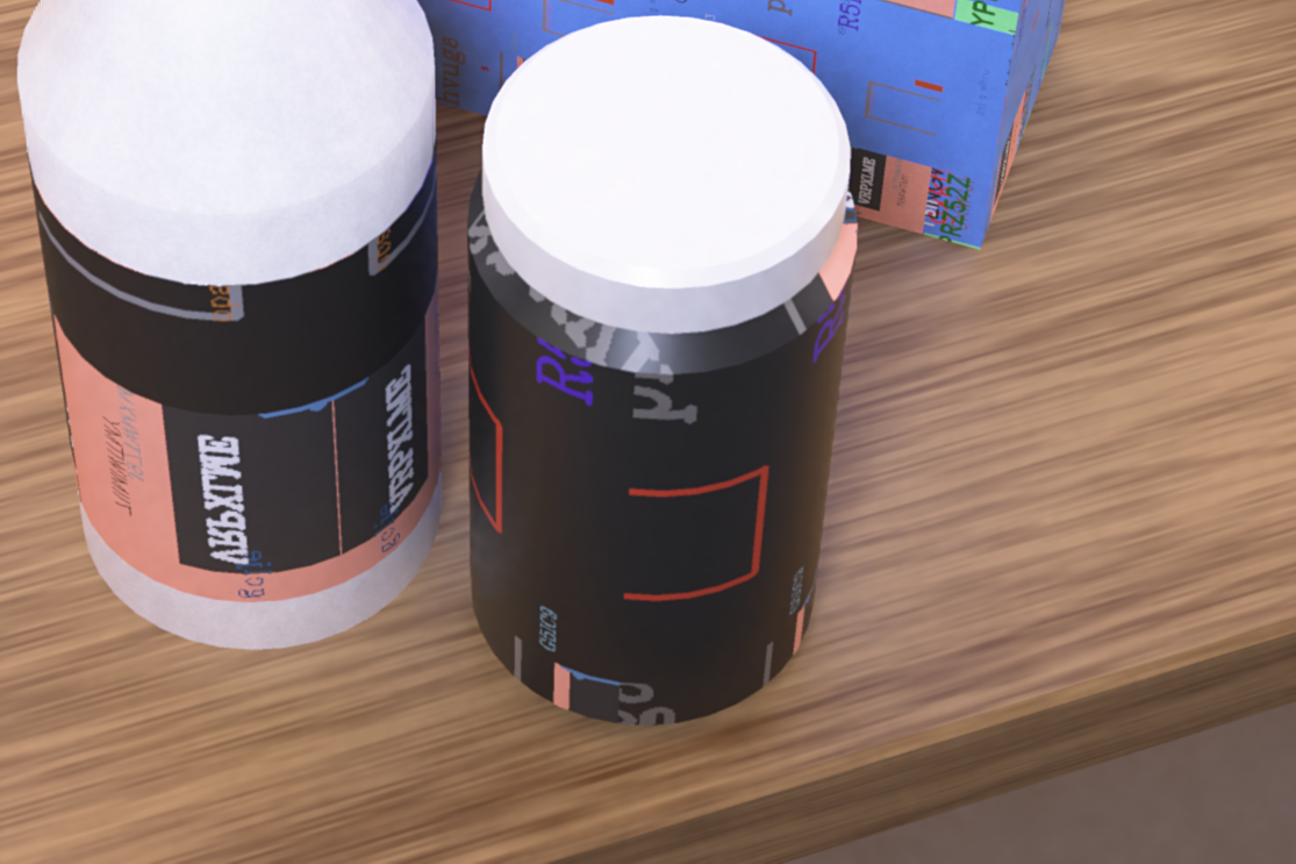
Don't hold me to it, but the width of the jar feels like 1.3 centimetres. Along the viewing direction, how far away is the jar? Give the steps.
True span ≈ 6.2 cm
Opposite edges: (469, 370), (840, 370)
Span in pixels = 840 - 469 = 371 px
Focal length ≈ 3630 px
Depth = focal length * true span / span in pixels = 3630 * 6.2 / 371 = 60.7 cm
